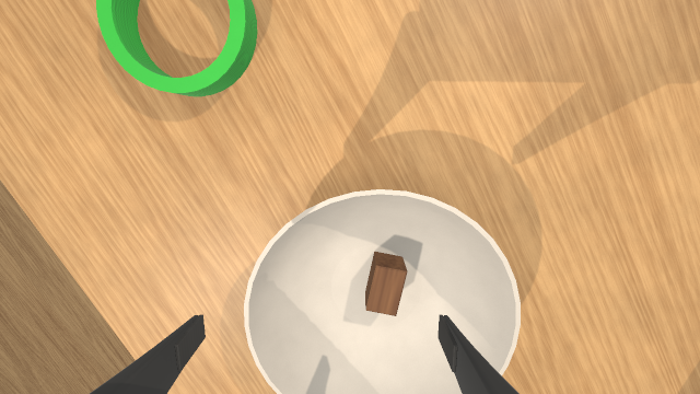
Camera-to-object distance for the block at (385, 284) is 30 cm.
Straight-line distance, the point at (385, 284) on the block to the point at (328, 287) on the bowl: 7.3 cm.
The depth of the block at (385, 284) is 30 cm.
